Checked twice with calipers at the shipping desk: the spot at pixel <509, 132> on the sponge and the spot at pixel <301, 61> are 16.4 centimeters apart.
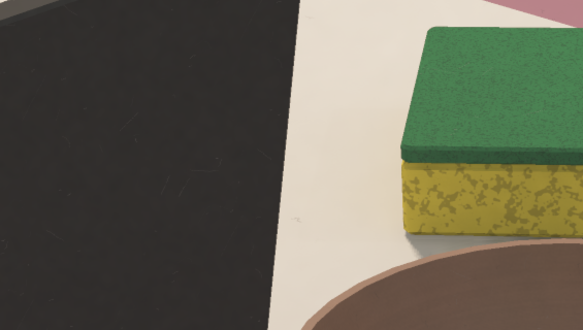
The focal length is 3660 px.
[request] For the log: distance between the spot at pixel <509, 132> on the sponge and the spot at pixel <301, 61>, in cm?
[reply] 16.4 centimeters
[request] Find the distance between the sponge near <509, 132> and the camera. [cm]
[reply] approx. 123.9 centimeters
